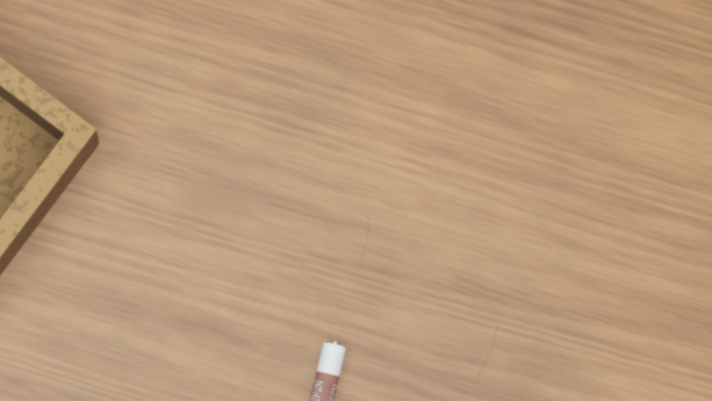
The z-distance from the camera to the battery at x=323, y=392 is 273 centimeters.
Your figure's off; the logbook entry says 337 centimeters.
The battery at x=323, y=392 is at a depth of 337 centimeters.
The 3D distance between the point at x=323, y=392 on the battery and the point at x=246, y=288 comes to 7 centimeters.
